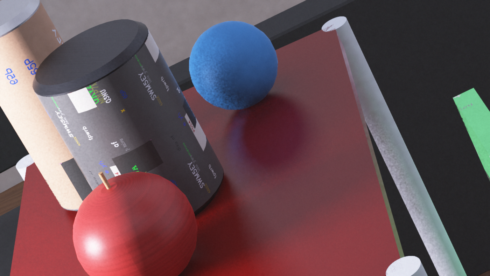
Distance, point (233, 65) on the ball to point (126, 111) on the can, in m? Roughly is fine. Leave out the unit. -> 0.12
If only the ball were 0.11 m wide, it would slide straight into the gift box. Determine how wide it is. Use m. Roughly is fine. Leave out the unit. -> 0.06
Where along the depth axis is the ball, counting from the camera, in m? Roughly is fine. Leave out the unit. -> 0.93
